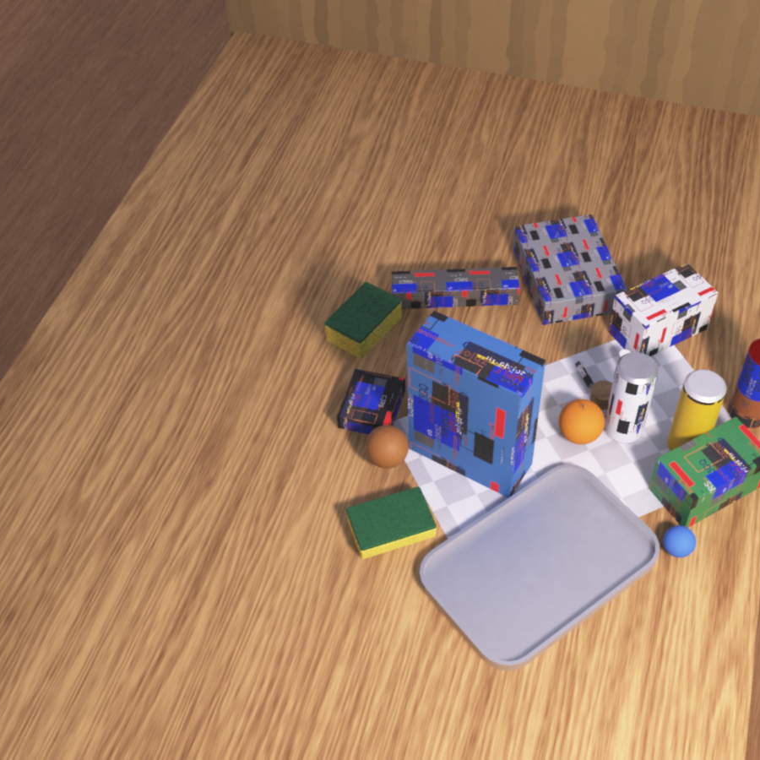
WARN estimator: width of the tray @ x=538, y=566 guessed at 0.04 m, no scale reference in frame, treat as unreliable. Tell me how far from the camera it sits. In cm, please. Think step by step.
Real span ≈ 18.8 cm
Edges: (496, 506), (583, 621)
Span in the image = √((583 - 496)² + (621 - 506)²) = 144 px
Focal length ≈ 1100 px
Depth = focal length · real span / span in the image = 1100 · 18.8 / 144 = 143.6 cm
